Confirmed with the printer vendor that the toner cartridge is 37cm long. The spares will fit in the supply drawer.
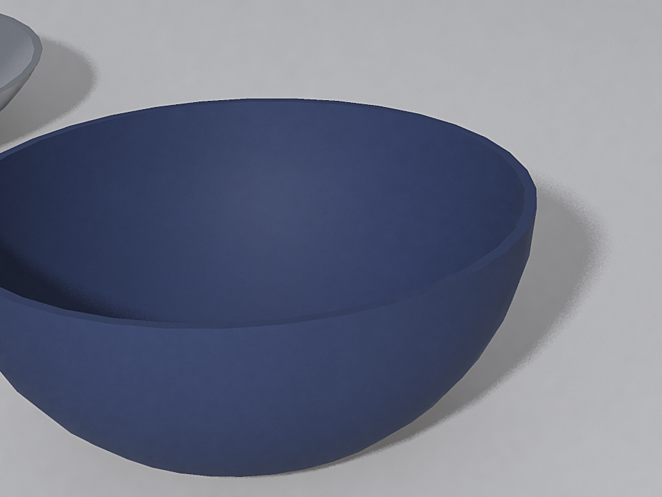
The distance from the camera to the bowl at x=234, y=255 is 59.3cm.
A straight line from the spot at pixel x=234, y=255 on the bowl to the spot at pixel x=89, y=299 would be 4.5cm long.
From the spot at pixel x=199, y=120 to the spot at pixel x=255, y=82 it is 20.6cm.
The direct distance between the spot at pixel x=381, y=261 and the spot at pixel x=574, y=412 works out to 7.3cm.
